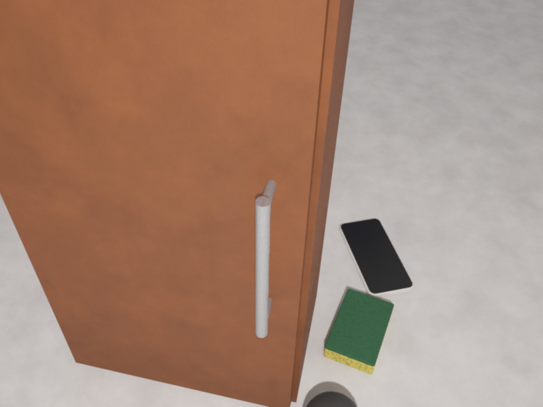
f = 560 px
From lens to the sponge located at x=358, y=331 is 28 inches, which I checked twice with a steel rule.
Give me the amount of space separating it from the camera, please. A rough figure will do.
28 inches

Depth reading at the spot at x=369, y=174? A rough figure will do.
about 38 inches

